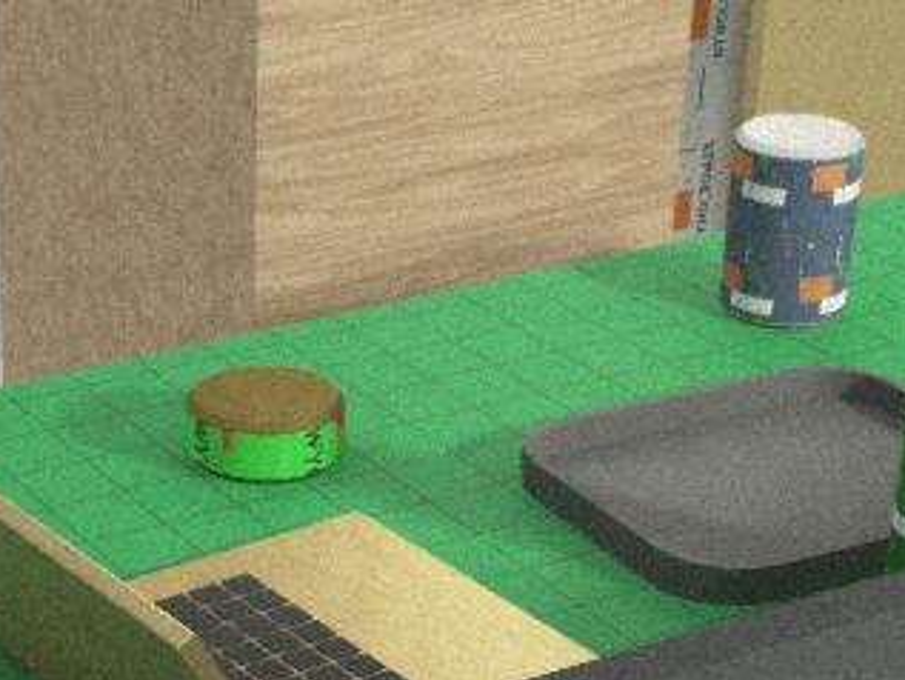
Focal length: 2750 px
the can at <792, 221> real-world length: 0.12 m.
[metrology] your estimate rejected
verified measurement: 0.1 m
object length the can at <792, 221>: 0.1 m.
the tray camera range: 1.19 m.
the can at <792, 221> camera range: 1.31 m.
